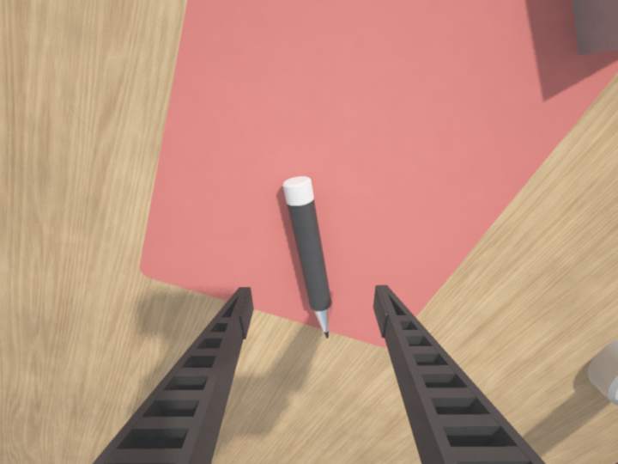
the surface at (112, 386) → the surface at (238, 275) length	17.6 cm.
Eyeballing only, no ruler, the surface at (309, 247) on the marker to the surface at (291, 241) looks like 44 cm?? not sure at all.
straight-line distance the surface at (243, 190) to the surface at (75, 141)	9.2 cm.
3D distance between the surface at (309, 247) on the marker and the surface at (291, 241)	2 cm.
